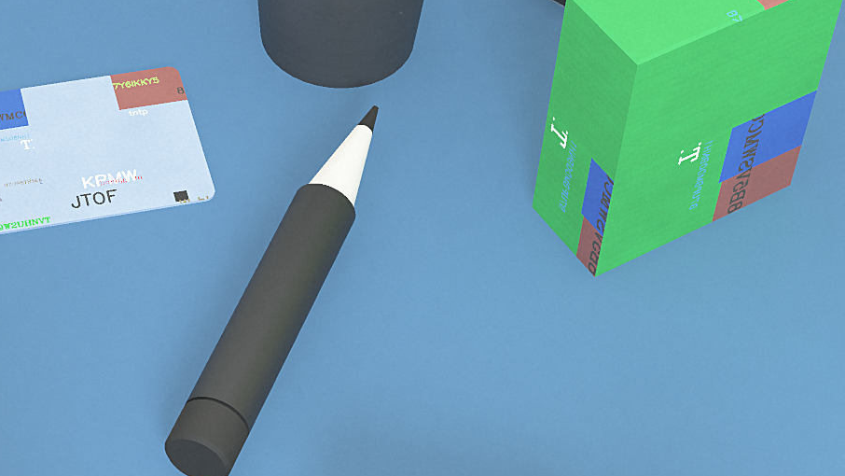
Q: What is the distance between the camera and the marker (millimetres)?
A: That's 595 millimetres.
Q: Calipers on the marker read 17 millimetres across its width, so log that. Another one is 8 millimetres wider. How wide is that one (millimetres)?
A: That would be 25 millimetres.
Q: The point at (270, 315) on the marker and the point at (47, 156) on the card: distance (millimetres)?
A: 94 millimetres
